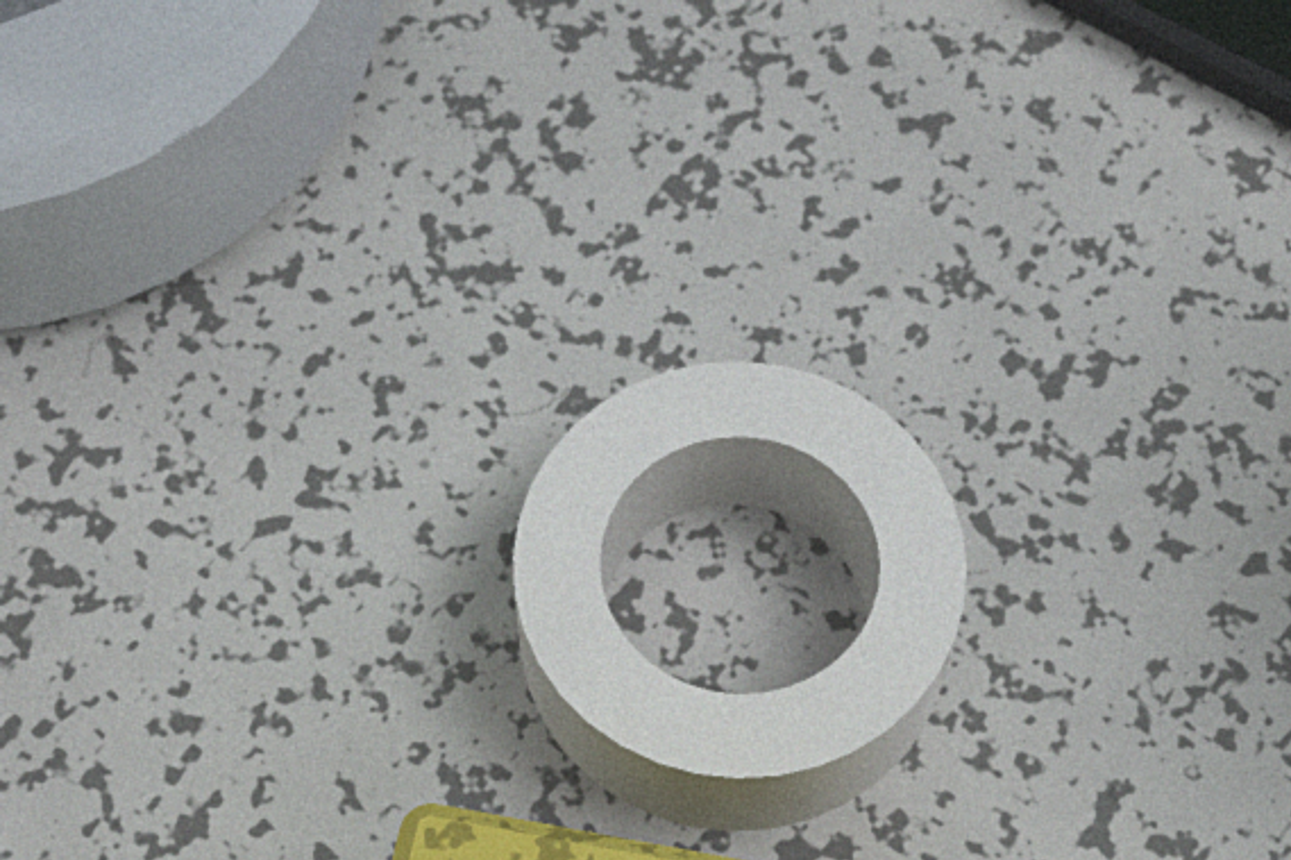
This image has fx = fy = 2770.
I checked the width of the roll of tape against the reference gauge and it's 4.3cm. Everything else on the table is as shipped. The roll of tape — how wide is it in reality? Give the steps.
Real size ≈ 4.3 cm (your figure)
Answer: 4.3 cm
